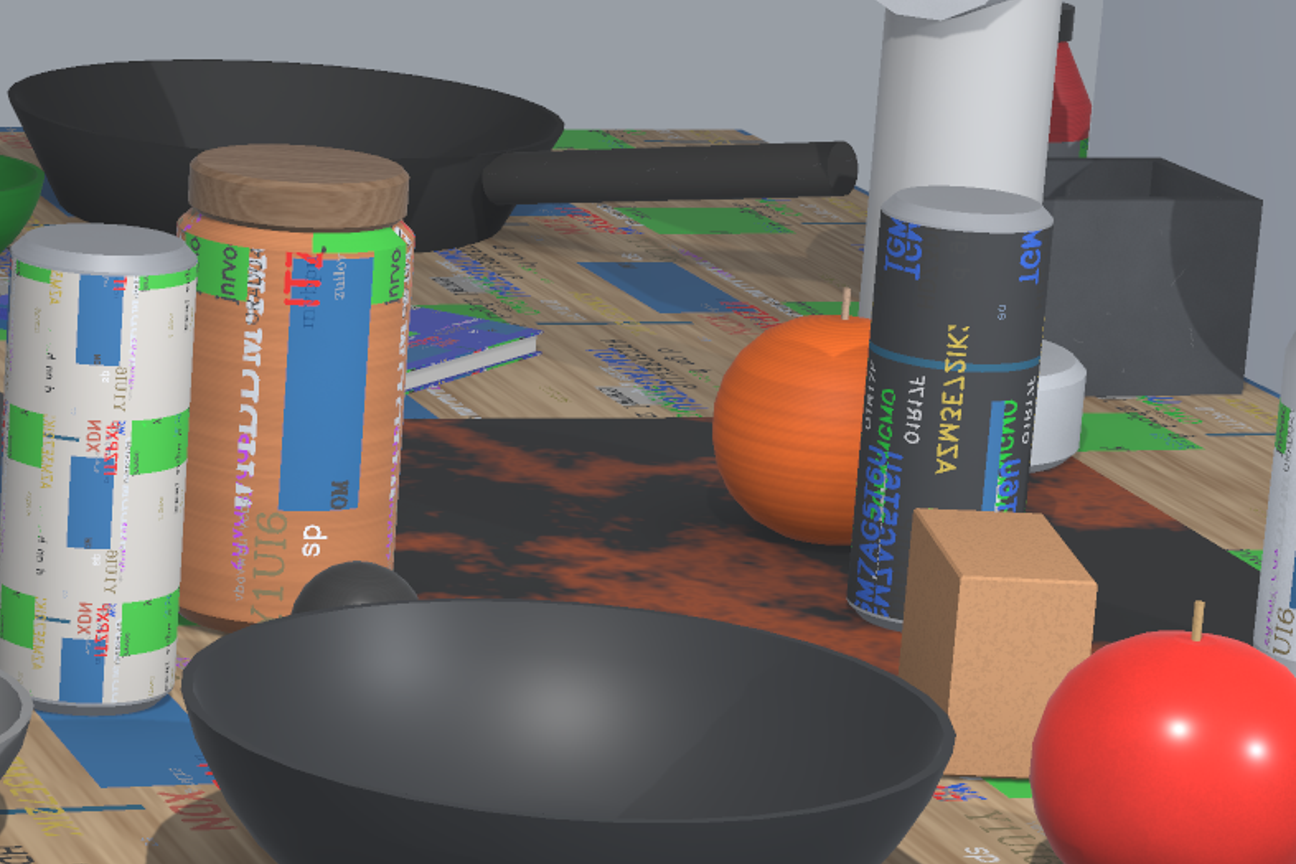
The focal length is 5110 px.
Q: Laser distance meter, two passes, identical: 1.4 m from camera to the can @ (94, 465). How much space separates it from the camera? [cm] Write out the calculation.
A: Distance = 140.0 cm, as given
Answer: 140.0 cm
